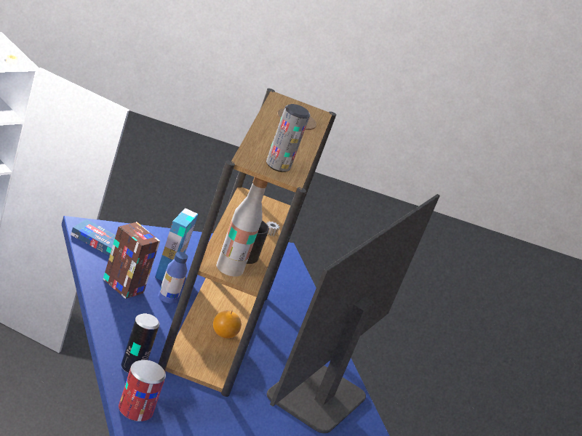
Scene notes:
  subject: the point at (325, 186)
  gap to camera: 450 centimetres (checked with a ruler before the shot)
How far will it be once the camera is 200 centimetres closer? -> 250 centimetres.
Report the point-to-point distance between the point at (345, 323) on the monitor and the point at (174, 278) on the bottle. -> 37 centimetres.
